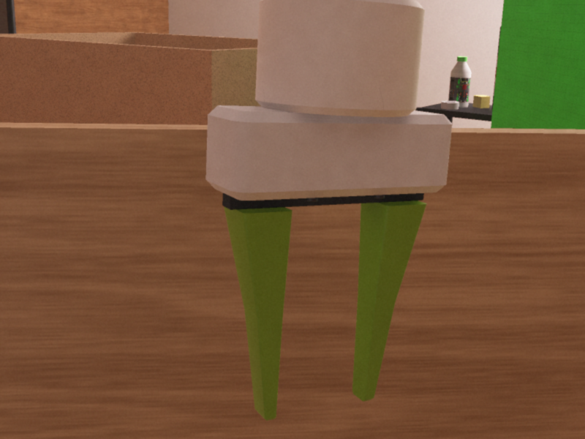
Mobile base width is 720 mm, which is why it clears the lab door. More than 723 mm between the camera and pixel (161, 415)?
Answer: No.
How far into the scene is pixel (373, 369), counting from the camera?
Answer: 355 mm.
